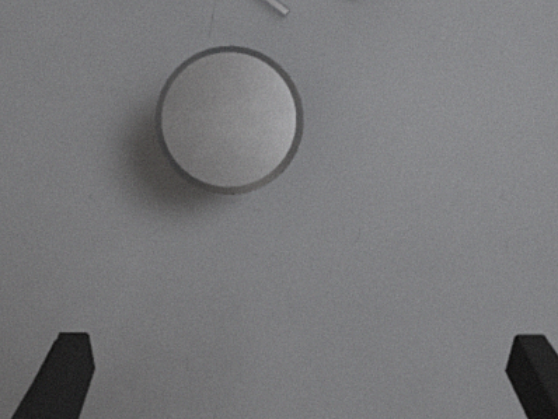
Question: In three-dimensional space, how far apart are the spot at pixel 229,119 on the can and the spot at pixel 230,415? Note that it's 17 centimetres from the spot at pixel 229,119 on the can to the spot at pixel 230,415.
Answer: 17 centimetres

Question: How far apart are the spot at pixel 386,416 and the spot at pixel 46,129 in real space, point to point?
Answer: 23.1 centimetres

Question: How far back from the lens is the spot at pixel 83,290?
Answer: 30.3 centimetres

